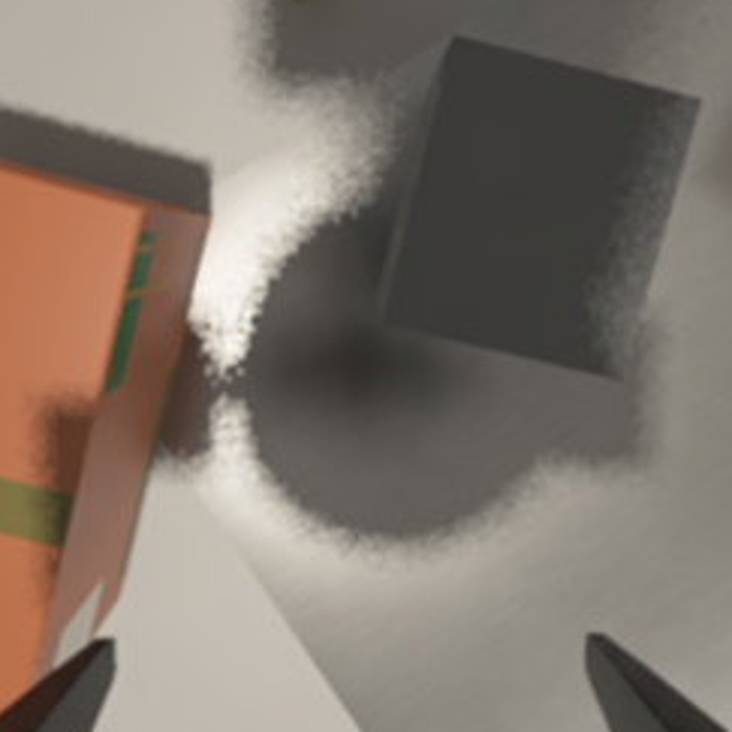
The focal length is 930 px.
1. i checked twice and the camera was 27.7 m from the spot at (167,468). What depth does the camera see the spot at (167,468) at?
That 27.7 m doesn't fit this picture. I'd estimate 27.7 cm.
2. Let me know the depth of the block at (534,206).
about 19.1 cm
